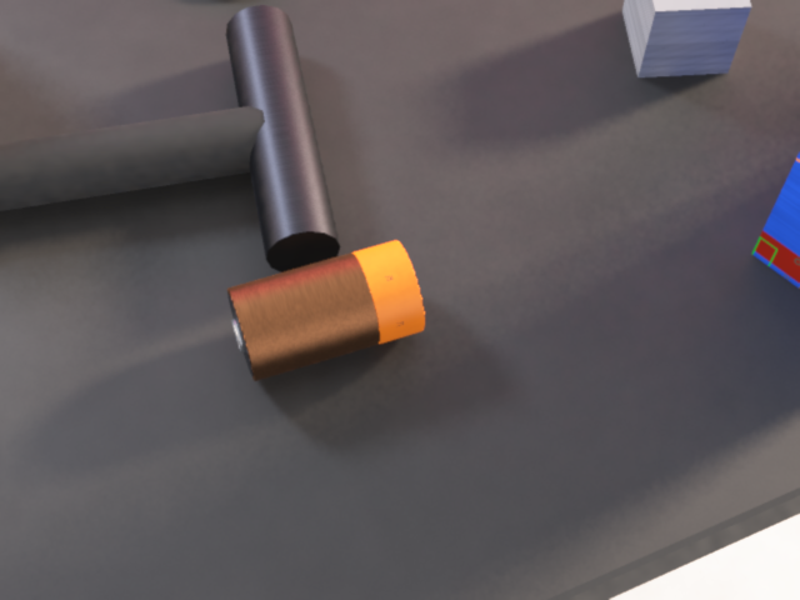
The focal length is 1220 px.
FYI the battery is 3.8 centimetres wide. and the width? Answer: 3.8 centimetres
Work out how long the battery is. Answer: About 7.4 centimetres
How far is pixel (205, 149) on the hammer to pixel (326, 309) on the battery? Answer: About 10.4 centimetres
